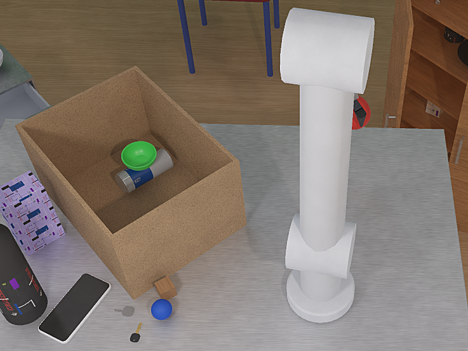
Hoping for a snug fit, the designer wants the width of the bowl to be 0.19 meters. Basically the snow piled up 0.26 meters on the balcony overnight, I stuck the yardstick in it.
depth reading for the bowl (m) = 1.63
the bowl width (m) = 0.08
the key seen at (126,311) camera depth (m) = 1.42
